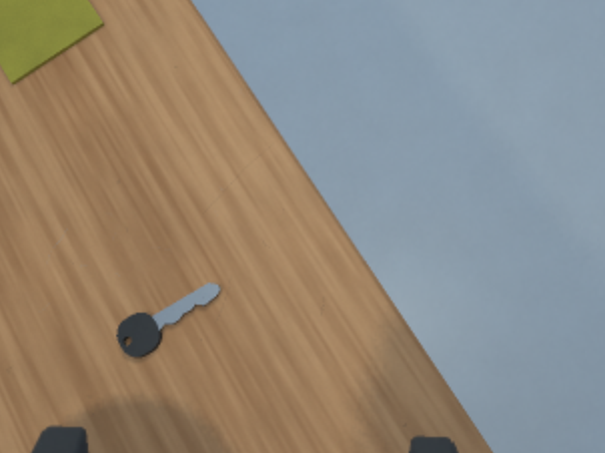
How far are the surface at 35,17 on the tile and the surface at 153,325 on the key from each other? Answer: 176 mm
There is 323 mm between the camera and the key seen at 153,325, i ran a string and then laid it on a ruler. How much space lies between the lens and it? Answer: 323 mm
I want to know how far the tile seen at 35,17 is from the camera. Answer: 381 mm
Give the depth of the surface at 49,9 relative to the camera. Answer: 382 mm
